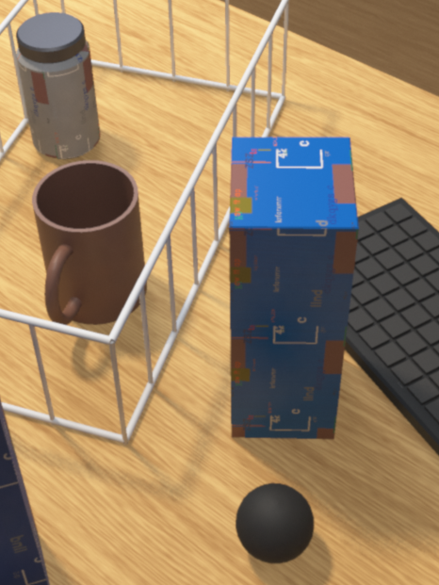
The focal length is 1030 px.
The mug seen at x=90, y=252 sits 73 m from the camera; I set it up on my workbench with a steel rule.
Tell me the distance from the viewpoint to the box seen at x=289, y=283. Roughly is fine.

approx. 60 cm

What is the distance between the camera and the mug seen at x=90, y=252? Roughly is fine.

73 m can't be right. It looks like about 73 cm.

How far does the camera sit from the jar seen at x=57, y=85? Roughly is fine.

approx. 85 cm

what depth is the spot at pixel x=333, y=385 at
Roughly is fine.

approx. 67 cm

